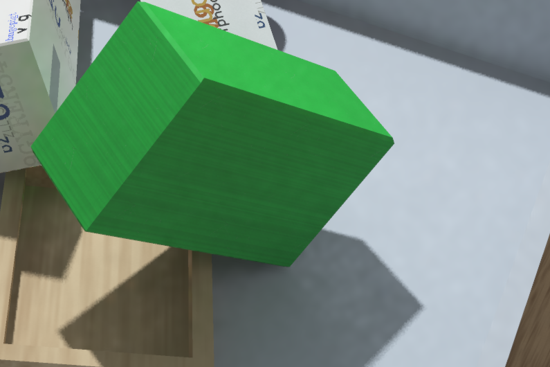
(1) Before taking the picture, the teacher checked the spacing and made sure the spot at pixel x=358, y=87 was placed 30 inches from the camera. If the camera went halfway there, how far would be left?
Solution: 15 inches
